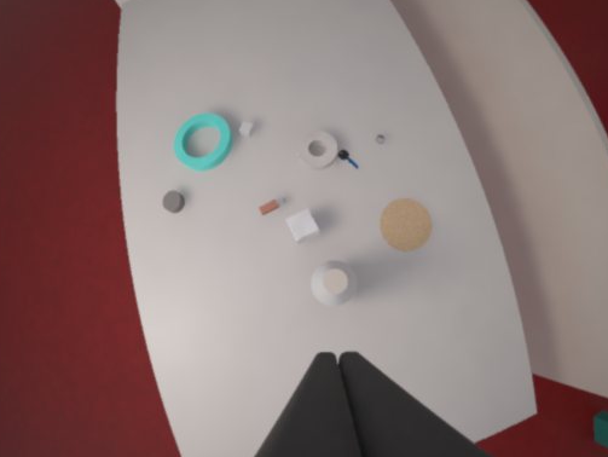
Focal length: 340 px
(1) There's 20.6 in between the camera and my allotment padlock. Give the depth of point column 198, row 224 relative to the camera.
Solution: 23.2 in
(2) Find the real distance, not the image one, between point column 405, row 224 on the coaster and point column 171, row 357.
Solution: 18.5 in
